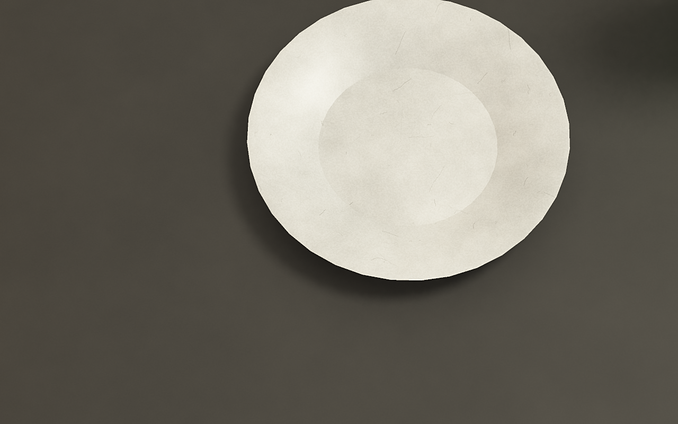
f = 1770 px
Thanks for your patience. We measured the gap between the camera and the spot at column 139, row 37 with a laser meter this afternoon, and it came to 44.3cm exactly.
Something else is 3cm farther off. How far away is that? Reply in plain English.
That would be 47.3cm.
